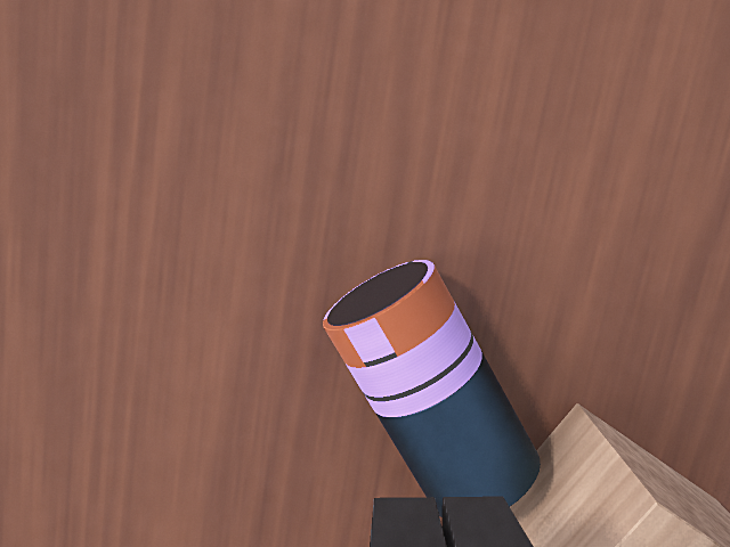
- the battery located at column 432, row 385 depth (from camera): 0.143 meters
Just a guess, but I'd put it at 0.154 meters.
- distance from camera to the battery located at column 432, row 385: 0.143 meters
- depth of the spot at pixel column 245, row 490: 0.175 meters
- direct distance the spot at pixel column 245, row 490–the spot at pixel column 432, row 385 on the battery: 0.061 meters
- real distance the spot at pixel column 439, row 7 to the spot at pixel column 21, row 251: 0.103 meters
